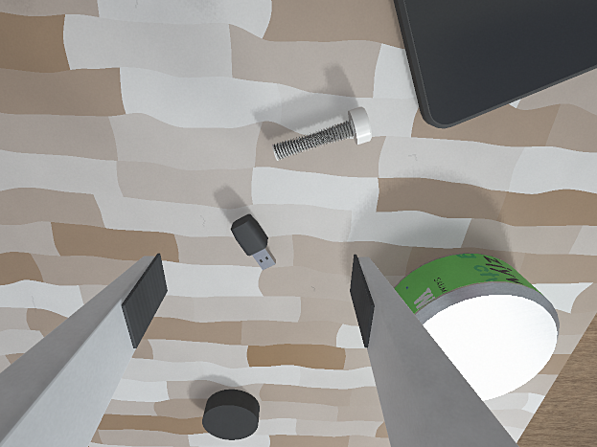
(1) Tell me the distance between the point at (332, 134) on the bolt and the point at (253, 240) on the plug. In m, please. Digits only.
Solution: 0.064
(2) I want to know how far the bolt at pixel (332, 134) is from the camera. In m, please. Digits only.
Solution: 0.142
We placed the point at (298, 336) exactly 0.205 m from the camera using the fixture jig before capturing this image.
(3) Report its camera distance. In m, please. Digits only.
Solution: 0.205
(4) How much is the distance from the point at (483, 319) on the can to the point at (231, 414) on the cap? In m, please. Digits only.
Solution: 0.171
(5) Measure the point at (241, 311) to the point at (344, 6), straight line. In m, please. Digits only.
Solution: 0.164
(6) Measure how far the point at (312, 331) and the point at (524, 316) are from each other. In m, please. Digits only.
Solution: 0.113
